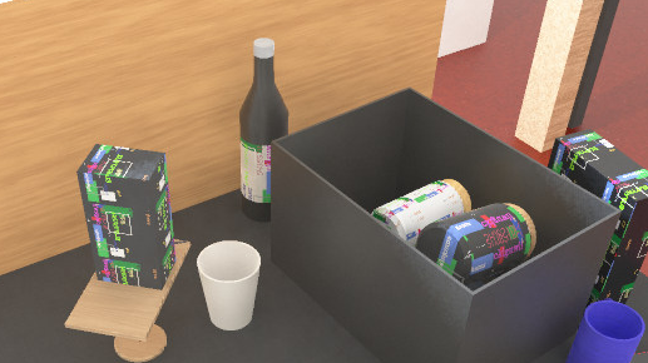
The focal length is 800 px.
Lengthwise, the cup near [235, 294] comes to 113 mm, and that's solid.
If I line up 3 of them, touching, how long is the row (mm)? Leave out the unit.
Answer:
339
